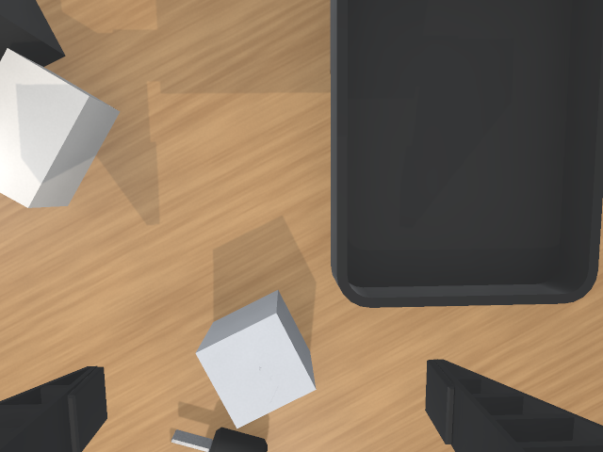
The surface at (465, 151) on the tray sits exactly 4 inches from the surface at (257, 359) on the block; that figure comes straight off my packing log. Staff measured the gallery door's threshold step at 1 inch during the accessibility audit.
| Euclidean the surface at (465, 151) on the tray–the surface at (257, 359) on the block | 4 inches |
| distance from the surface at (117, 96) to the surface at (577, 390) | 8 inches |
